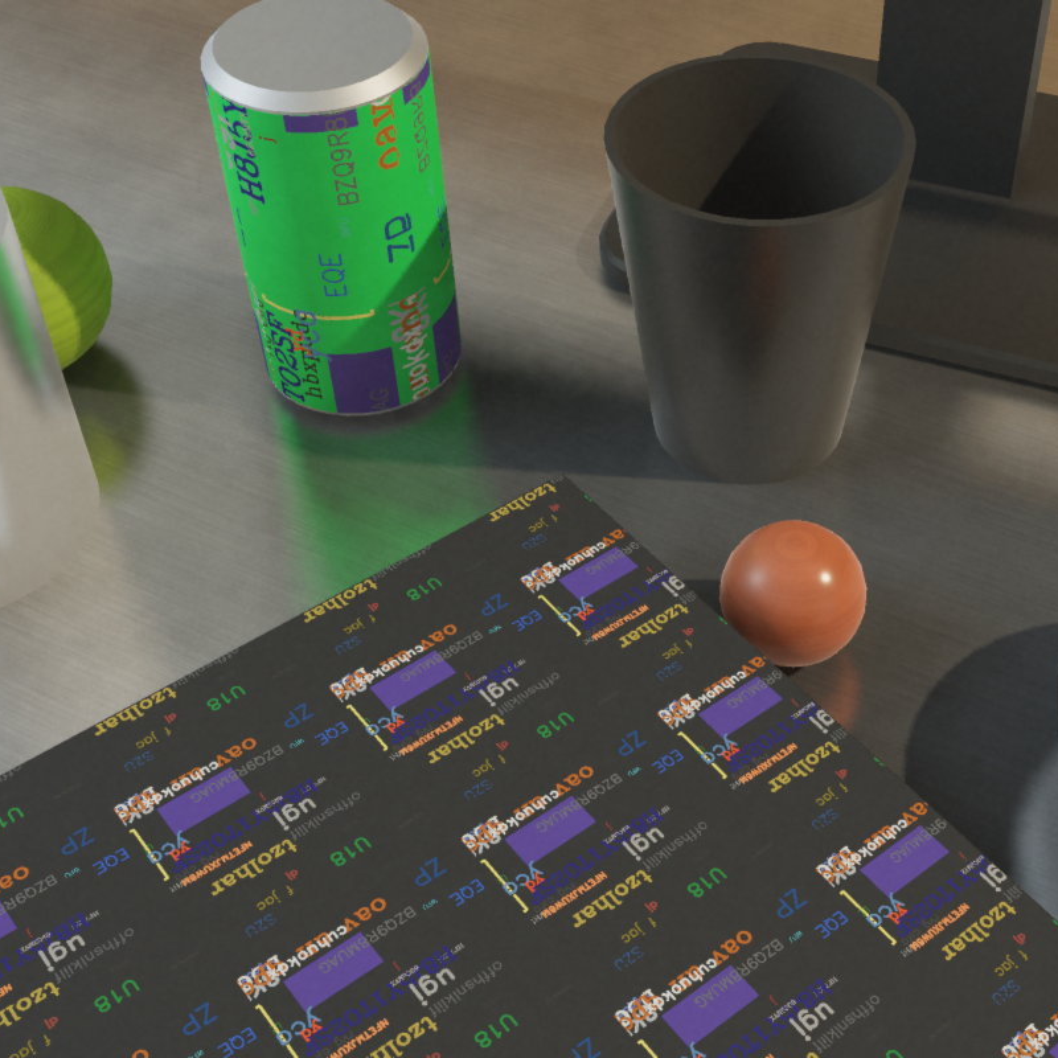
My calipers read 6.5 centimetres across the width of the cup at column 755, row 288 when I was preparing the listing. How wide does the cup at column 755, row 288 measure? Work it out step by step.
Physical size ≈ 6.5 cm (given)
There's nothing to calculate: the width is 6.5 cm.
